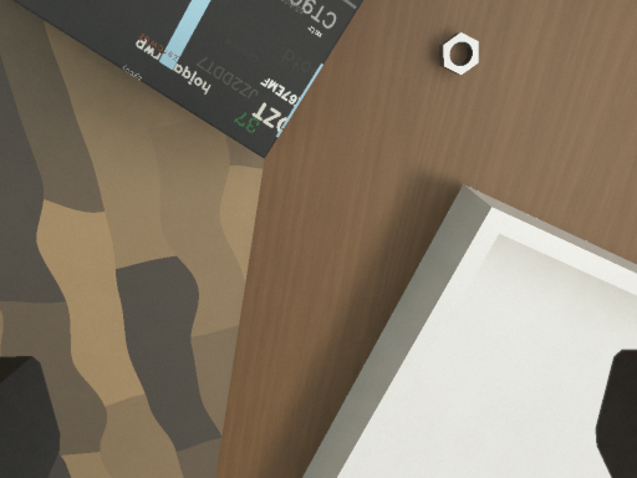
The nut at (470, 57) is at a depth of 20.1 cm.
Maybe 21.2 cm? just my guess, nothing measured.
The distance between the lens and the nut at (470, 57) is 20.1 cm.
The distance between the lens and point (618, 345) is 24.6 cm.
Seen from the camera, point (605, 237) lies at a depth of 23.2 cm.
